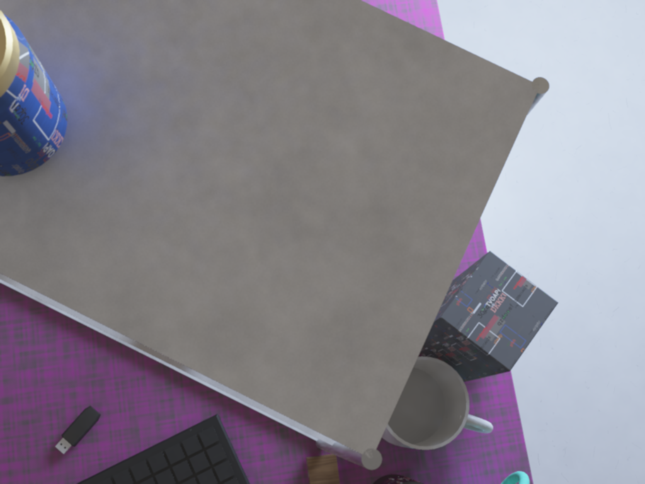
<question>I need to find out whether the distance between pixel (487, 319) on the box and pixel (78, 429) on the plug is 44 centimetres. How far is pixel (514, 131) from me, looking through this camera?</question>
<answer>48.2 centimetres.</answer>
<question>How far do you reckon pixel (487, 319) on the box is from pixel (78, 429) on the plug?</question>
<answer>43.6 centimetres.</answer>
